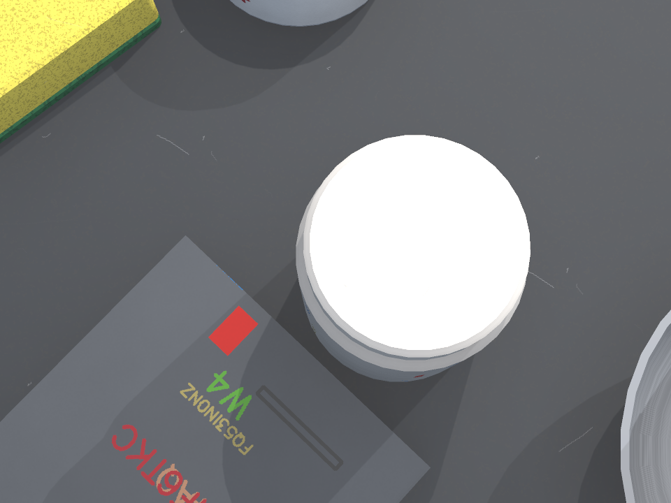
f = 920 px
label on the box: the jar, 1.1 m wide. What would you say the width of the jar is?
That 1.1 m doesn't fit this picture. I'd estimate 0.074 m.

